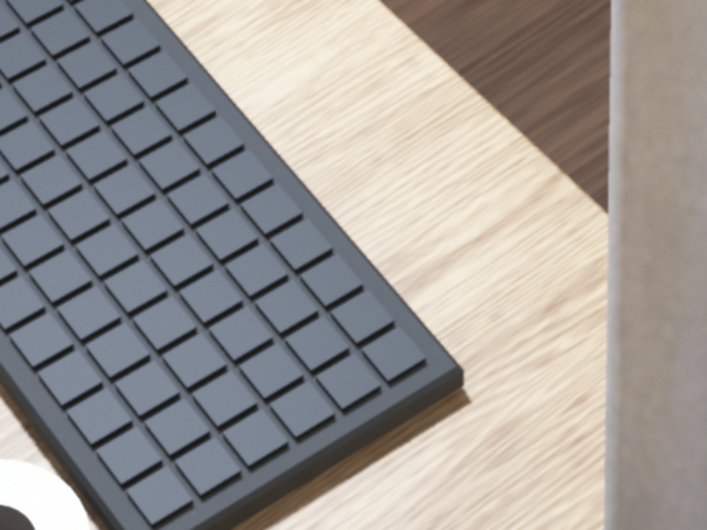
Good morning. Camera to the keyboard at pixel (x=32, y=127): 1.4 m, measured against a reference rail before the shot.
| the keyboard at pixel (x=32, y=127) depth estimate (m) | 1.4 |
